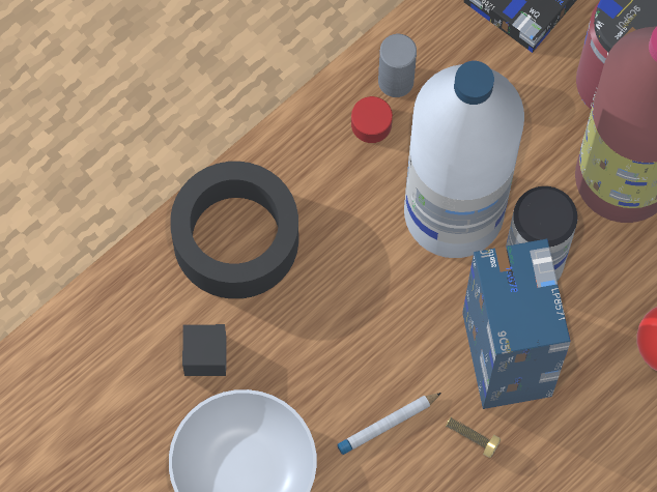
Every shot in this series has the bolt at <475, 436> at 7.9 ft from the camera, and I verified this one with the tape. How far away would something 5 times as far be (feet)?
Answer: That would be 39.5 ft.
